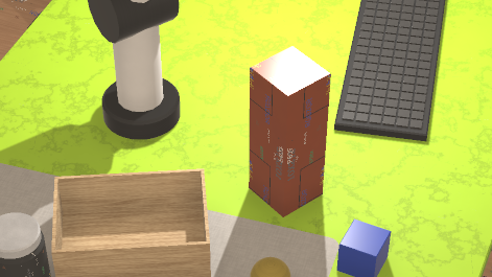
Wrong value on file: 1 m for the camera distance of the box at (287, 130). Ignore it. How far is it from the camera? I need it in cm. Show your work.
True size: about 9.7 cm
Opposite edges: (250, 131), (326, 132)
Size in pixels = sqrt((326 - 250)^2 + (132 - 131)^2) = 76 px
Focal length: about 1180 px
Distance from the camera = focal length * true size / size in pixels = 1180 * 9.7 / 76 = 150.6 cm
